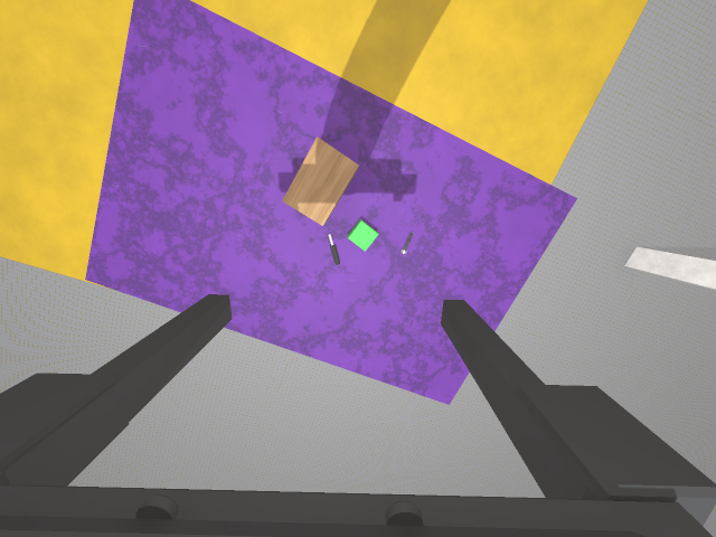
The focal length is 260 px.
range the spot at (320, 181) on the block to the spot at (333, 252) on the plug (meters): 0.12
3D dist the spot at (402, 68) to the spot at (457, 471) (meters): 2.04
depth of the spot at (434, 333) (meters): 0.46
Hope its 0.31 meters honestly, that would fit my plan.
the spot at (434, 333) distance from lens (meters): 0.46
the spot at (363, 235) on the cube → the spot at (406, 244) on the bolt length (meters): 0.08
